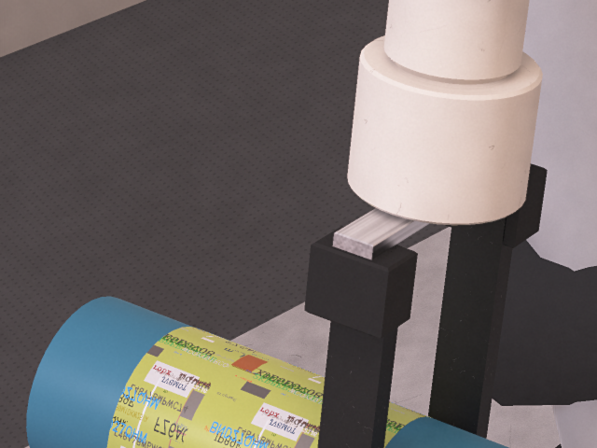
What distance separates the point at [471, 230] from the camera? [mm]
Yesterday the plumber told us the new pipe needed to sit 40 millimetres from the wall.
933

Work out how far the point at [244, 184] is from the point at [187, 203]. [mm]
87

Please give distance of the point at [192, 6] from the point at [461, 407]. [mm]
3142

